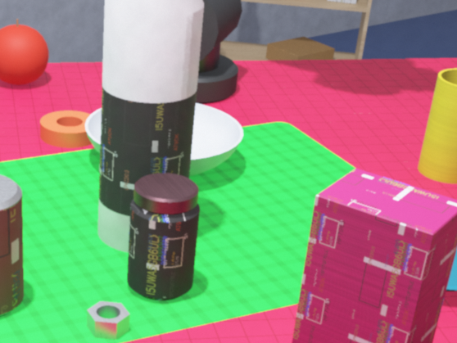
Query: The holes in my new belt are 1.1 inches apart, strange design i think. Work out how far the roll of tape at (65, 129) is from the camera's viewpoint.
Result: 46 inches.
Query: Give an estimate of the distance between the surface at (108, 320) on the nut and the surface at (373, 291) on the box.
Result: 8.9 inches.
